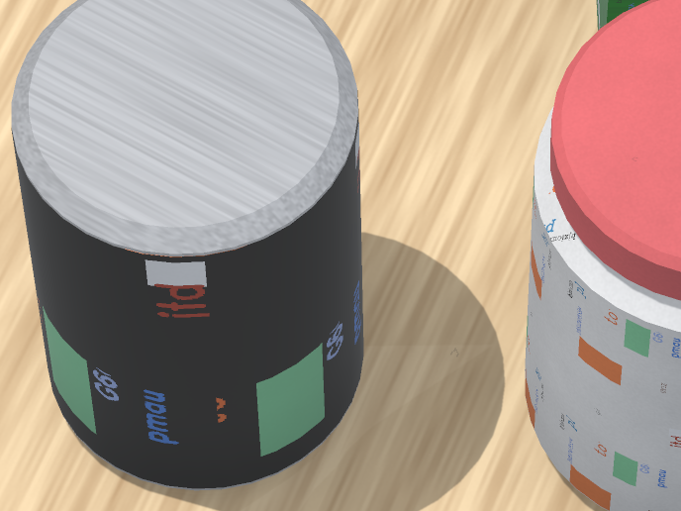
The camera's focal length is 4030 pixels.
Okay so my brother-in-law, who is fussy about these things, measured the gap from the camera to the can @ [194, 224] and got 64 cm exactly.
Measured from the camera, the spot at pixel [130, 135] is 65 cm away.
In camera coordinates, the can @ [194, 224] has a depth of 64 cm.
